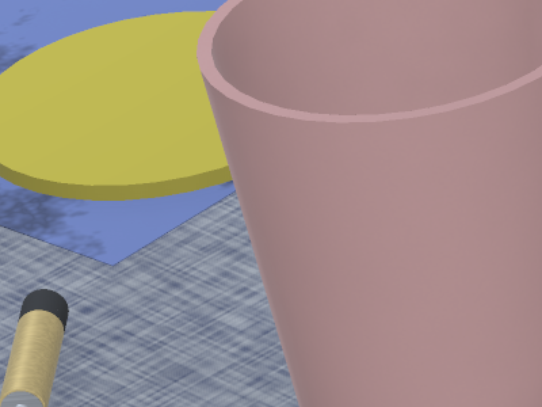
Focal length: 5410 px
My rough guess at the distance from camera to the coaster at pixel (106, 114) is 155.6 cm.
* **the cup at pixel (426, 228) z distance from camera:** 104.9 cm
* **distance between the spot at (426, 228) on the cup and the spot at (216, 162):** 21.1 cm
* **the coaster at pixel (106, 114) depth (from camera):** 128.4 cm
